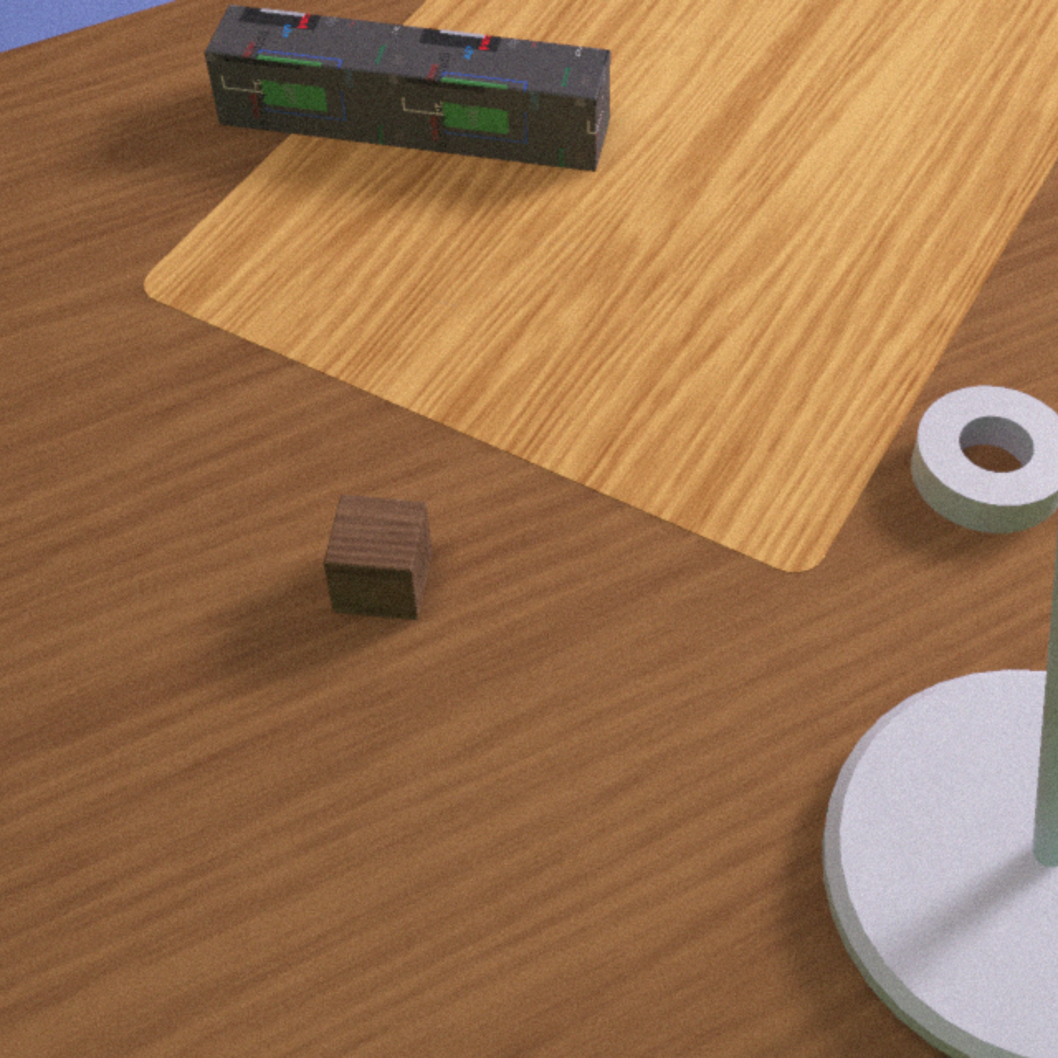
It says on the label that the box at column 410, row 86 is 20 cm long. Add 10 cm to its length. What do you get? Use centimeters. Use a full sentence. That comes to 30 cm.
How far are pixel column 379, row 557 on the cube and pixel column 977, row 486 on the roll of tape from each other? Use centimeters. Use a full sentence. A string stretched from pixel column 379, row 557 on the cube to pixel column 977, row 486 on the roll of tape would measure 24.8 cm.
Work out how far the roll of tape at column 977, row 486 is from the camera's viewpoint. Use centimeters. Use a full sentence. The depth of the roll of tape at column 977, row 486 is 70.6 cm.
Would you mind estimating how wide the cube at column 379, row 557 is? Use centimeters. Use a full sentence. The cube at column 379, row 557 has a width of 4.1 cm.
